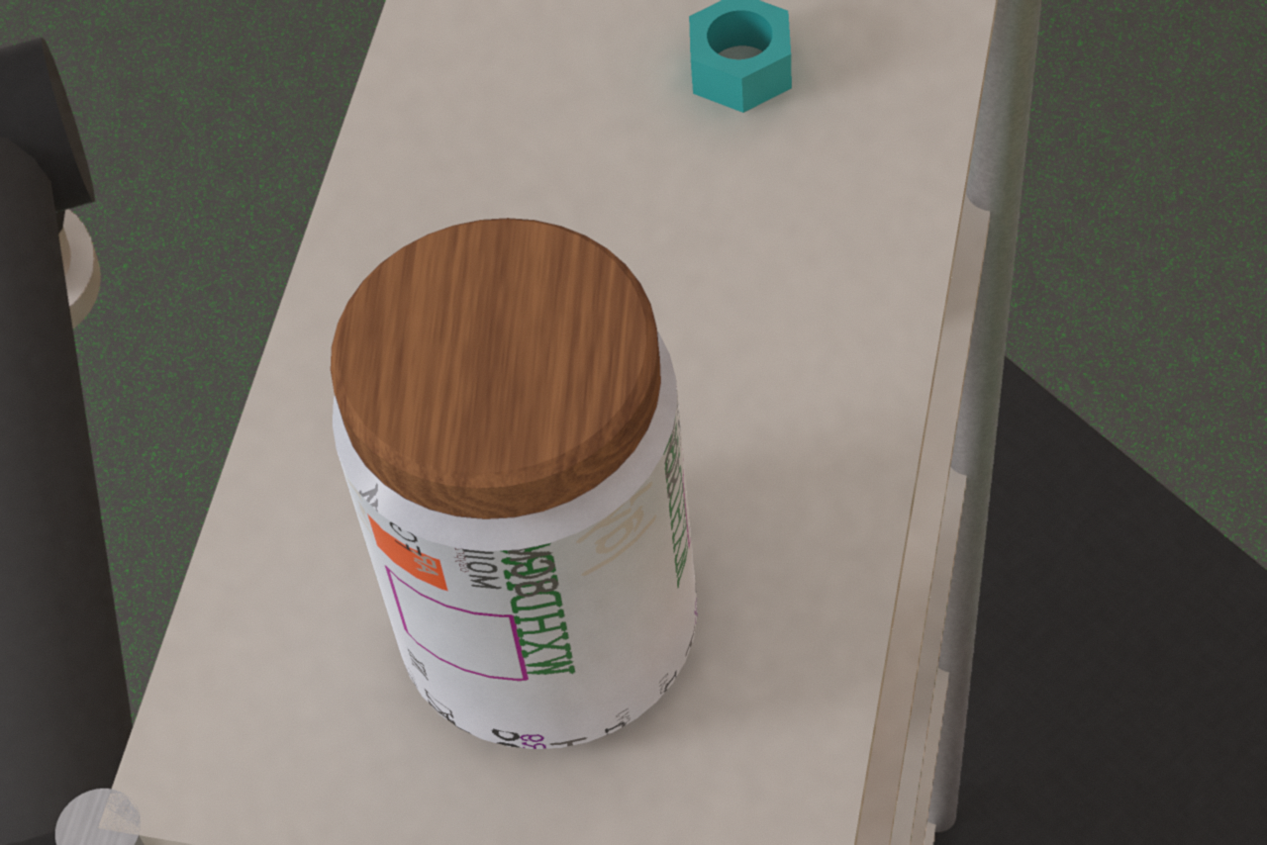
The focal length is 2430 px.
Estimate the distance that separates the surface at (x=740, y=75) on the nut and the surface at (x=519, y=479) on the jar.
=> I get 20.6 centimeters.
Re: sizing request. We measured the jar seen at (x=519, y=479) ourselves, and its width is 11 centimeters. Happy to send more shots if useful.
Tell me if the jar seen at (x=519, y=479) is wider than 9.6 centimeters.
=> Yes
